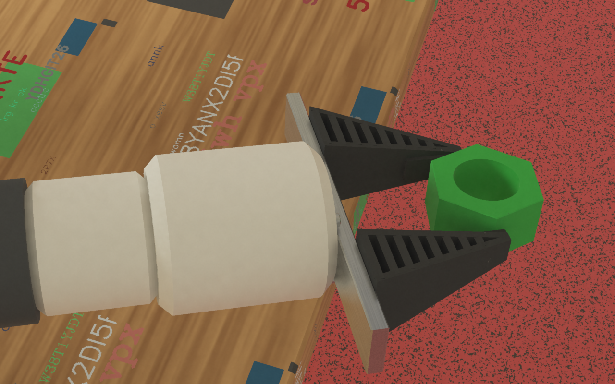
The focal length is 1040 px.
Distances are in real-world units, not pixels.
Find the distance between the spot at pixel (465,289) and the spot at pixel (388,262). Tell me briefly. Estimated: 899 millimeters.
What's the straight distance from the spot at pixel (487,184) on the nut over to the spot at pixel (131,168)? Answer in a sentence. The distance is about 213 millimeters.
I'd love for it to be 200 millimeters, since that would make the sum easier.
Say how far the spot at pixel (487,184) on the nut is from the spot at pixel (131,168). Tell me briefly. roughly 213 millimeters
